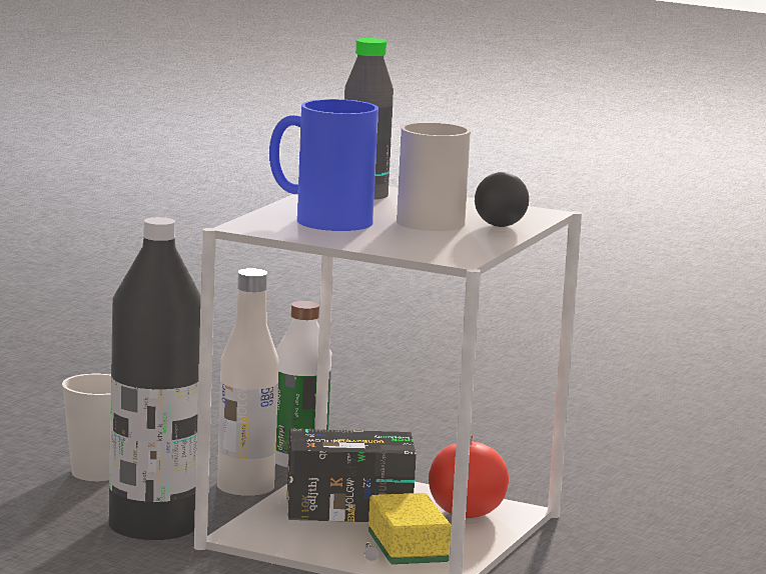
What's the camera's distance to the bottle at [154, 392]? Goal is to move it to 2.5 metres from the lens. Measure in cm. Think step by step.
Physical span ≈ 8.3 cm
Opposite edges: (112, 377), (198, 379)
Span in the image = √((198 − 112)² + (379 − 377)²) = 86 px
Focal length ≈ 2430 px
Distance = focal length × physical span ÷ span in the image = 2430 × 8.3 ÷ 86 = 234.5 cm
